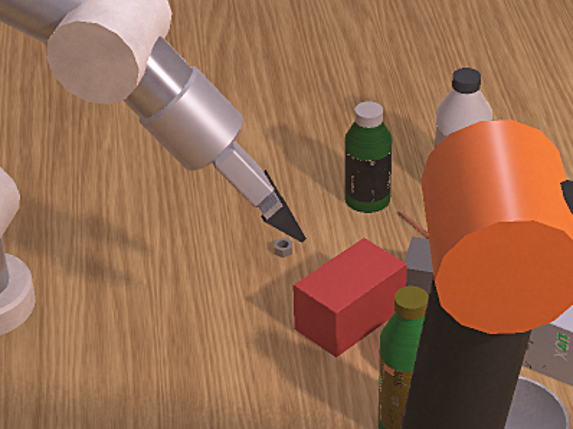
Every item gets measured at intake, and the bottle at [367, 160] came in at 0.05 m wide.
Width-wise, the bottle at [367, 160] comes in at 0.05 m.
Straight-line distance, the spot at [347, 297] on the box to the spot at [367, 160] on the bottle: 0.22 m.
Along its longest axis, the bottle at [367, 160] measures 0.13 m.
